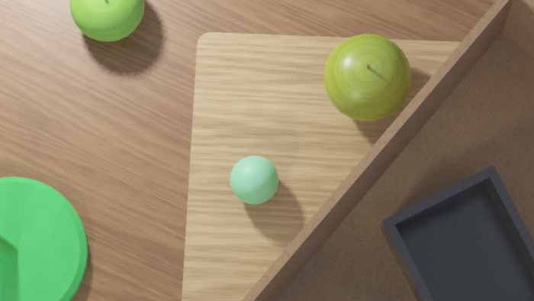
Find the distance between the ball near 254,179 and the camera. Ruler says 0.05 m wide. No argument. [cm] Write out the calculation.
Physical size = 5.0 cm (as stated)
Opposite edges: (230, 180), (278, 180)
Size in the image = 278 - 230 = 48 px
Focal length ~ 1830 px
Depth = focal length * physical size / size in the image = 1830 * 5.0 / 48 = 190.6 cm
